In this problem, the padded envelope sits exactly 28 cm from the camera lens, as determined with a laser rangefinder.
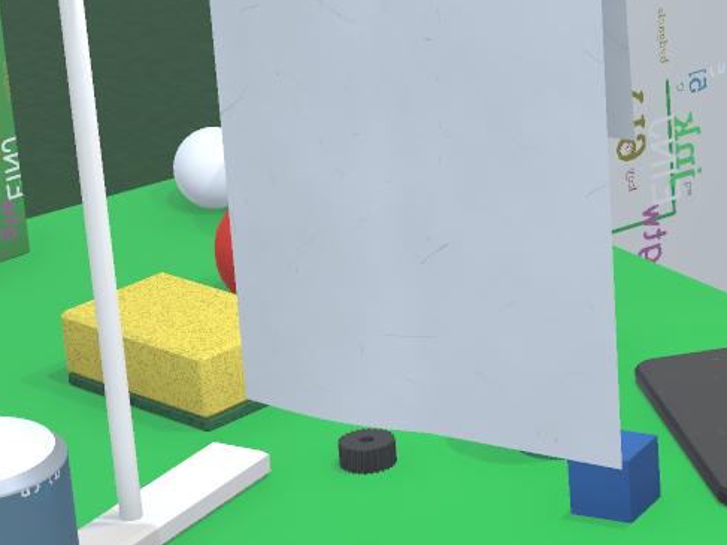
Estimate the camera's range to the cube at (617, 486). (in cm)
144 cm
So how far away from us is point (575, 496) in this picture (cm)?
145 cm
